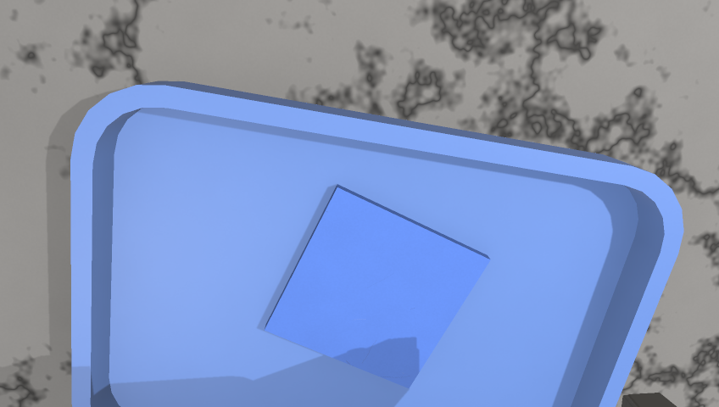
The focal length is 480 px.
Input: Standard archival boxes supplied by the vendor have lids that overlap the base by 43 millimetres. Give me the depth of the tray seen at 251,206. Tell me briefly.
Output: About 176 millimetres.
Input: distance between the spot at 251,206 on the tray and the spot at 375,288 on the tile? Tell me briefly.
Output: Roughly 56 millimetres in a straight line.
